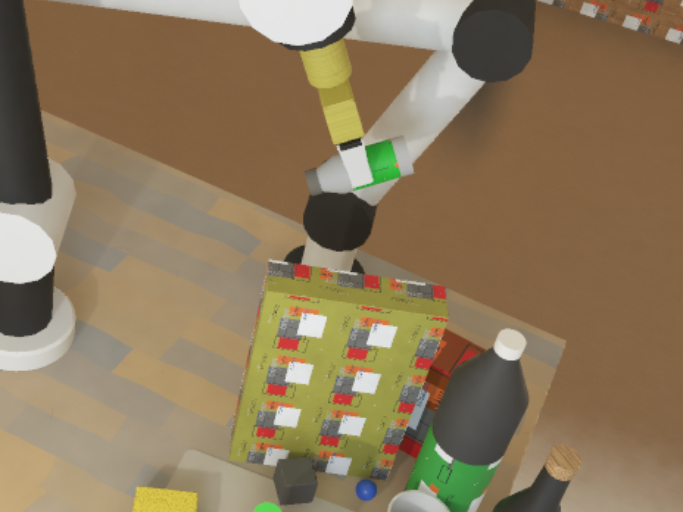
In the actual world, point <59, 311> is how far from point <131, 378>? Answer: 13 centimeters
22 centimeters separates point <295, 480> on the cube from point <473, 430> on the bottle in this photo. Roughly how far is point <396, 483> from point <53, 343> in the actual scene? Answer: 43 centimeters
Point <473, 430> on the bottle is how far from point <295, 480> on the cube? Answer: 22 centimeters
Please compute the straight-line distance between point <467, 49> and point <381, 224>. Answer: 142.4 centimeters
